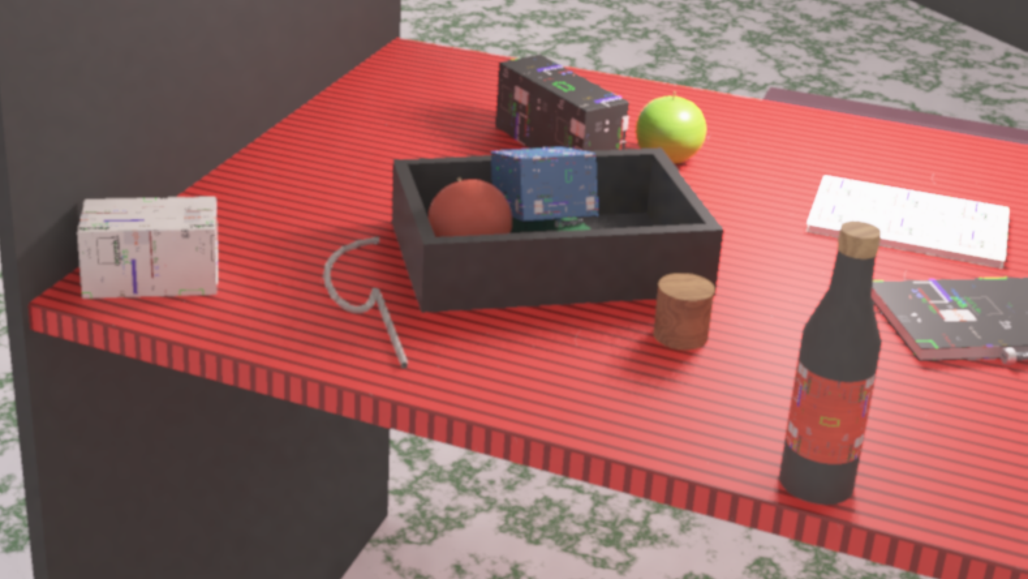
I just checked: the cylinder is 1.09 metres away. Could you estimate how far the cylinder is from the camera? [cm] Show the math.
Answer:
Depth = 109.0 cm (given)
So the depth is 109.0 cm.
